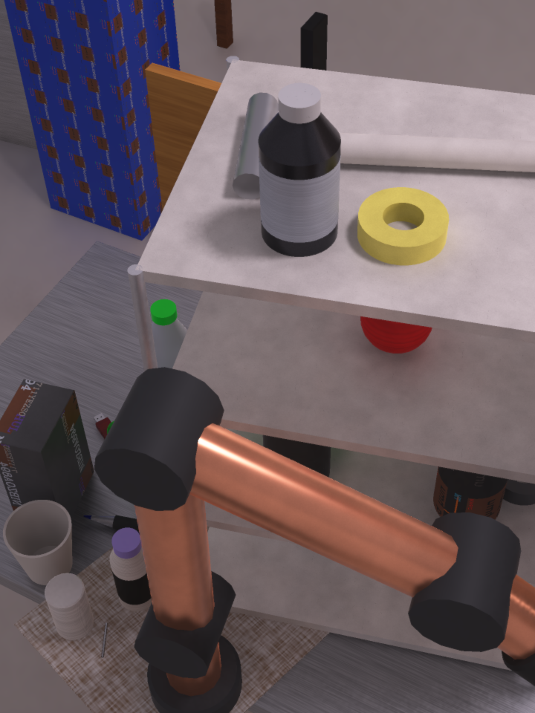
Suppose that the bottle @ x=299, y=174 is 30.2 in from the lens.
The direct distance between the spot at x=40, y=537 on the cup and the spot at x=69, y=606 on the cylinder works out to 5.6 in.
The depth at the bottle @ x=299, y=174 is 30.2 in.
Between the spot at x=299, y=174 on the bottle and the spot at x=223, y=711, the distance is 23.6 in.
